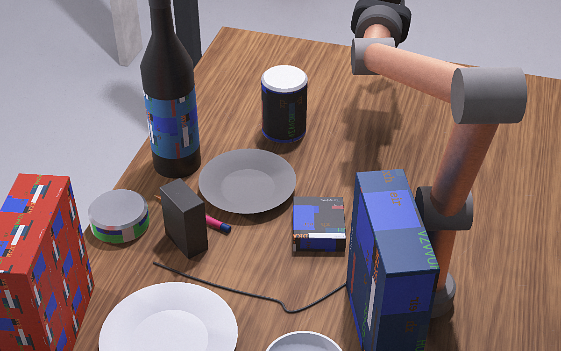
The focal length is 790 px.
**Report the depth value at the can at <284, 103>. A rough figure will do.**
~49 in

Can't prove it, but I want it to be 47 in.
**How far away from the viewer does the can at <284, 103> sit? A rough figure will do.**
~49 in

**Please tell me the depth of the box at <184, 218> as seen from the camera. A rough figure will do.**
~41 in

